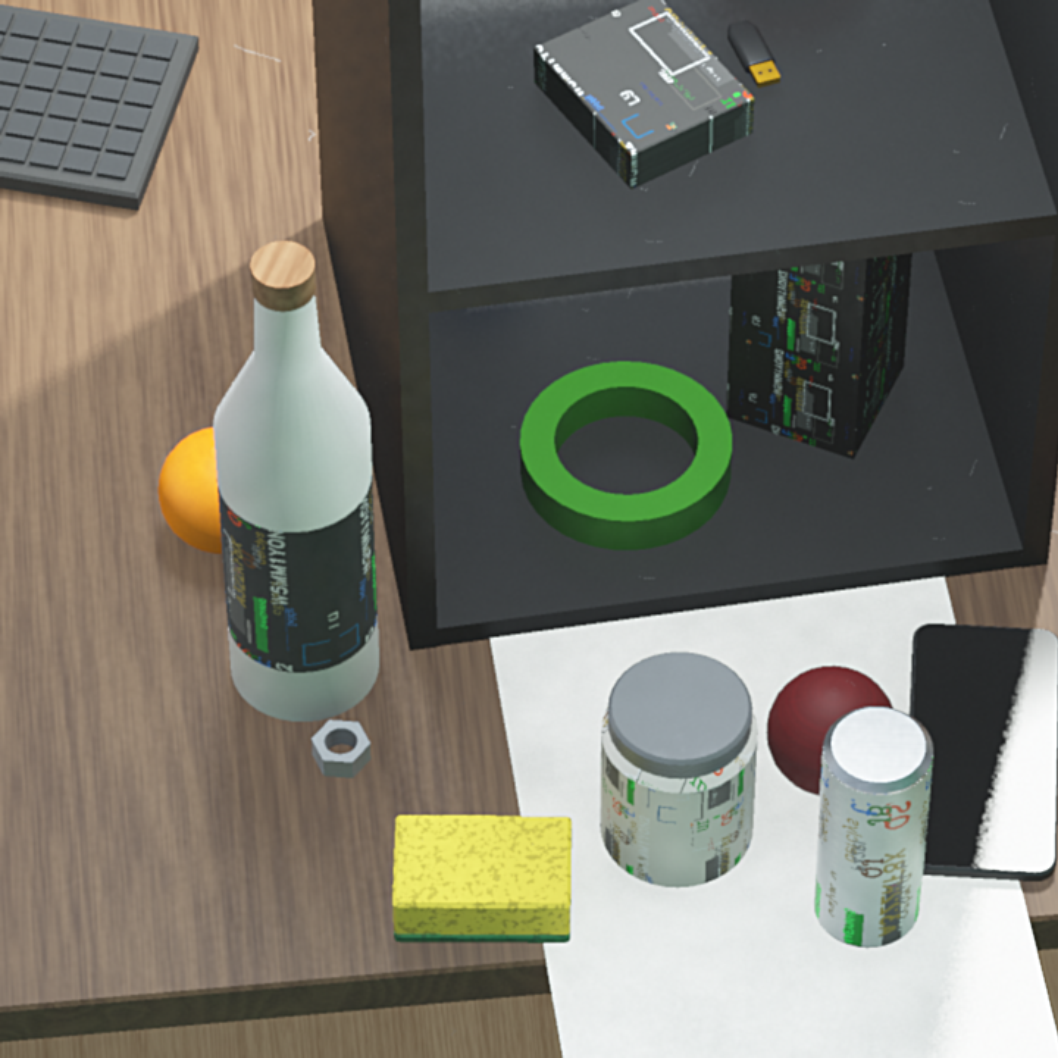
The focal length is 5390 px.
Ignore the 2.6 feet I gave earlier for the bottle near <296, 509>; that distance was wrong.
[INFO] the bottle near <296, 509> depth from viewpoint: 8.6 feet
